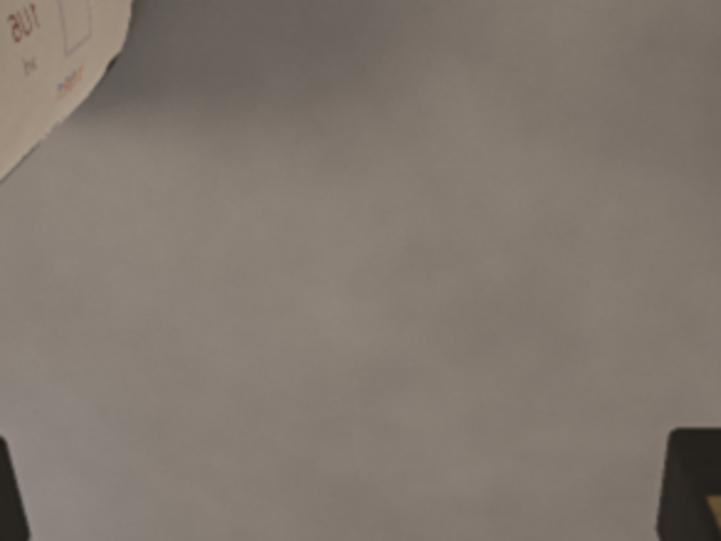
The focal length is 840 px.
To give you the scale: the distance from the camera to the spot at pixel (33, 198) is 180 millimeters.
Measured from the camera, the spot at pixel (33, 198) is 180 millimeters away.
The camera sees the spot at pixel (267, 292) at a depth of 189 millimeters.
